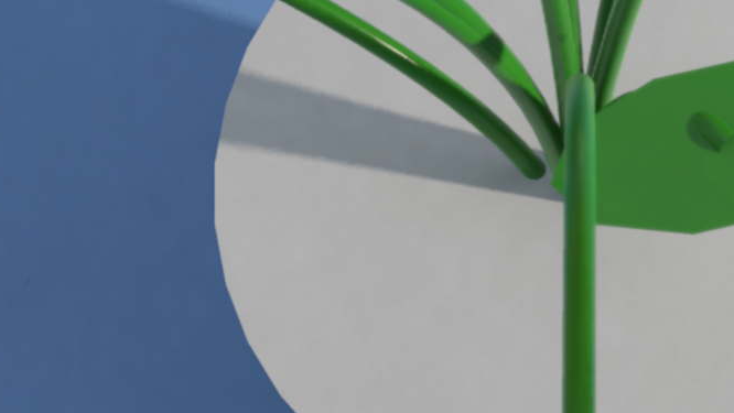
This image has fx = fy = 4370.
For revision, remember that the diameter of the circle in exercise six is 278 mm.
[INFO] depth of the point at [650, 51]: 736 mm.
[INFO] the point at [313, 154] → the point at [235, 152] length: 13 mm.
